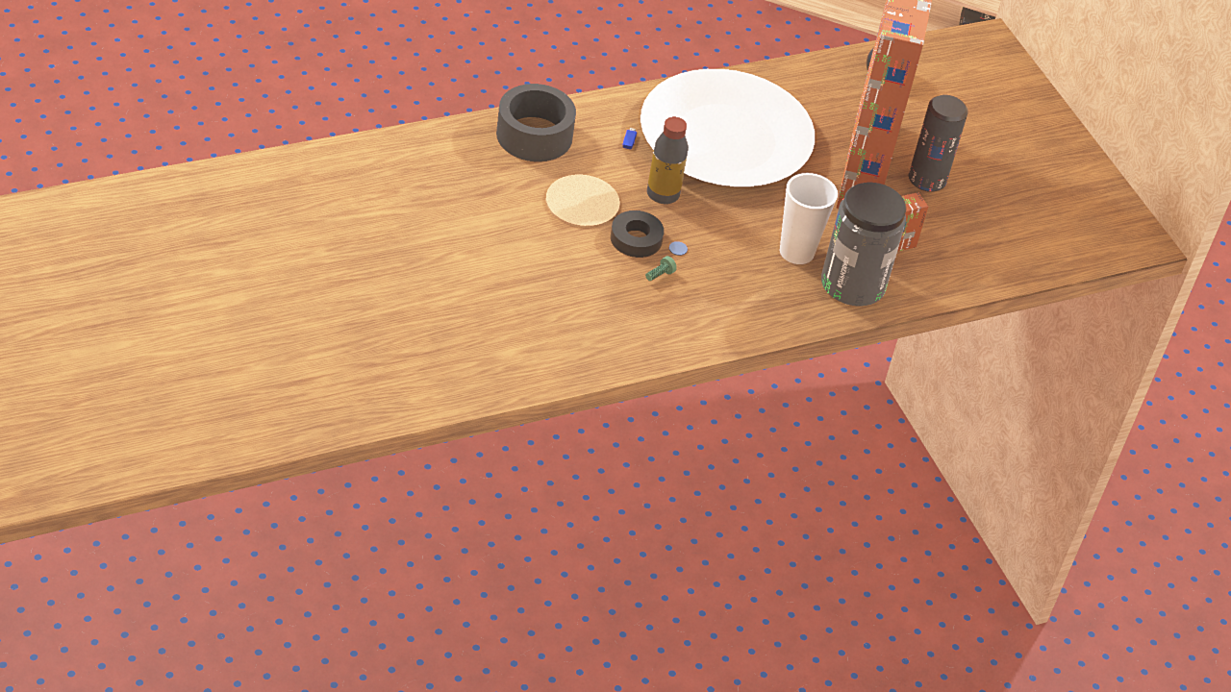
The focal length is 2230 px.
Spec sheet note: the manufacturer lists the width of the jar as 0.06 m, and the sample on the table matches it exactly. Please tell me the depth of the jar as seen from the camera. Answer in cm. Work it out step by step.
True size: about 6.0 cm (from the question)
Edge pixels: (832, 235), (895, 252)
Apparent size = sqrt((895 - 832)^2 + (252 - 235)^2) = 65 px
Depth = focal length * true size / apparent size = 2230 * 6.0 / 65 = 205.8 cm
